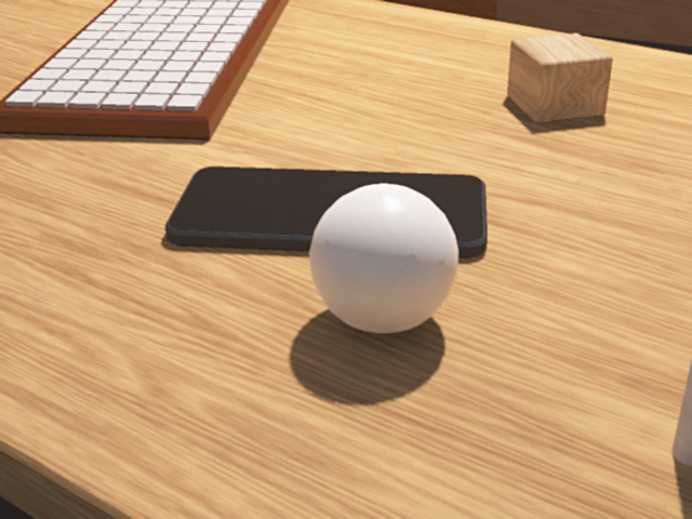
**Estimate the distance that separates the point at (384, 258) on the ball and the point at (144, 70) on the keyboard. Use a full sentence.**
Measured point to point, the point at (384, 258) on the ball and the point at (144, 70) on the keyboard are 0.308 m apart.

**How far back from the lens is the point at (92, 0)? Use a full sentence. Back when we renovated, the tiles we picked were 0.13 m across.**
Relative to the camera, the point at (92, 0) sits at a depth of 0.777 m.

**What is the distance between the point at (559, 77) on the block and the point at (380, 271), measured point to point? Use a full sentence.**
Taking depth into account, the point at (559, 77) on the block and the point at (380, 271) are 0.249 m apart.

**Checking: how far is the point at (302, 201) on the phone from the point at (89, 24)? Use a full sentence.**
Taking depth into account, the point at (302, 201) on the phone and the point at (89, 24) are 0.313 m apart.

